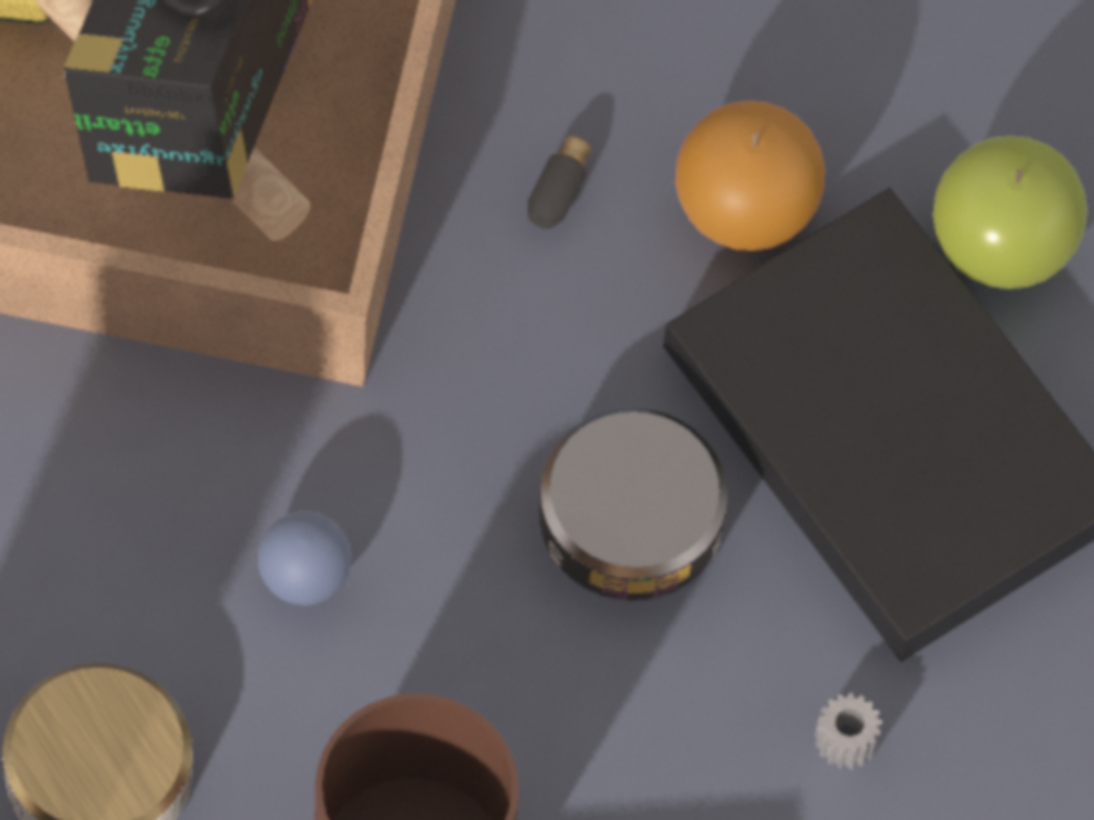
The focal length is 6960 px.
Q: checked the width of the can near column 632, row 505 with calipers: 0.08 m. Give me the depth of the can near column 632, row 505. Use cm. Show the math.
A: Physical size ≈ 8.0 cm (from the question)
Endpoints: (540, 504), (725, 504)
Size in pixels = 725 - 540 = 185 px
Depth = focal length × physical size / size in pixels = 6960 × 8.0 / 185 = 301.0 cm
